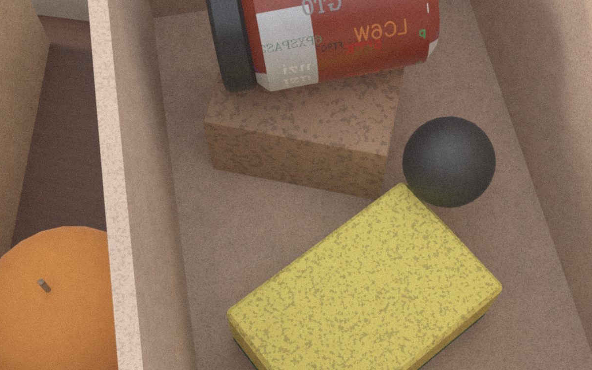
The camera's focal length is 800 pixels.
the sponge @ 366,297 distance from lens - 14 inches.
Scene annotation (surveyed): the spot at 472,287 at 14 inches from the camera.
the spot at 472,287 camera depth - 14 inches.
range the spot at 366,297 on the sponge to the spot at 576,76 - 5.2 inches.
